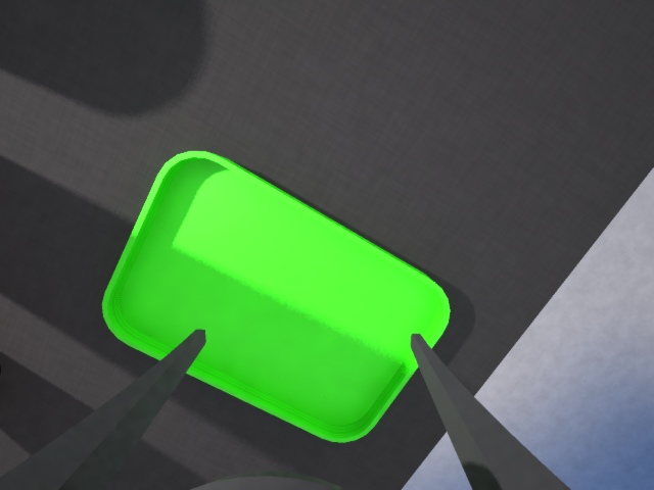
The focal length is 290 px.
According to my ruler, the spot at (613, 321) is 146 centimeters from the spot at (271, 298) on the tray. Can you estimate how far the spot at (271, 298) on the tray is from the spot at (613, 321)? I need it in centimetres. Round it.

146

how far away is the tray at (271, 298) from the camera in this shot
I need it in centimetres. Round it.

18

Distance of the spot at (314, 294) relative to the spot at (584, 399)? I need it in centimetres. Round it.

155

